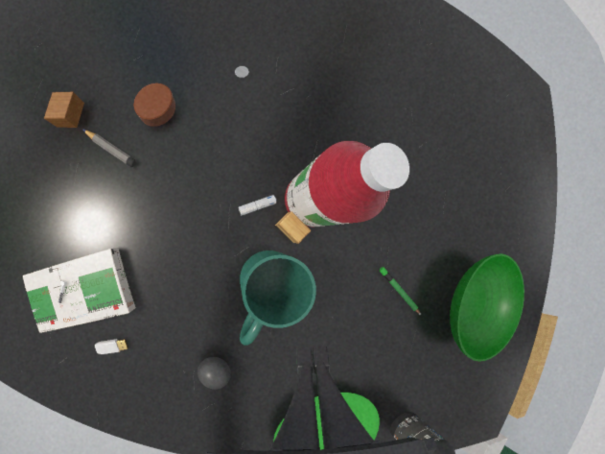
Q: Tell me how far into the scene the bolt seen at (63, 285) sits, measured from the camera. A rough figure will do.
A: Roughly 10in from the viewpoint.
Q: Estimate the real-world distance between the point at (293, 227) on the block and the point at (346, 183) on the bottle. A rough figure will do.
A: approx 5in
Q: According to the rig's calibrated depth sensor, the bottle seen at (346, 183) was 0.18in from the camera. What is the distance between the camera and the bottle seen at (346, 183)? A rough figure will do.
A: 0.18in can't be right. It looks like about 8in.
